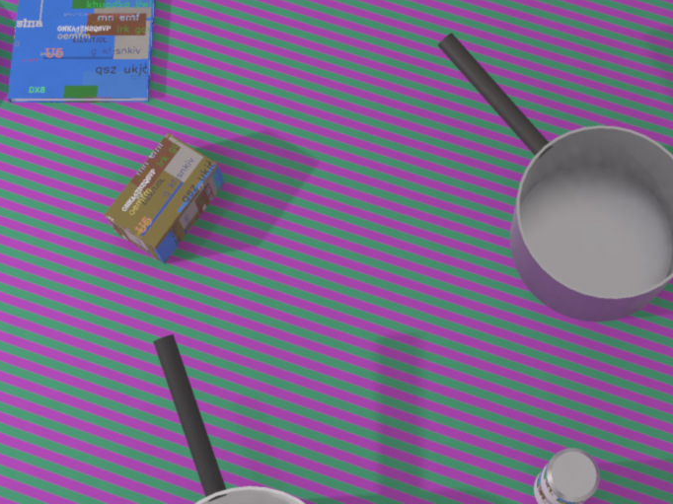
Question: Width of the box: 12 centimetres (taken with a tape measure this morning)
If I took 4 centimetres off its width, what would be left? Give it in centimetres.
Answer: 8 centimetres

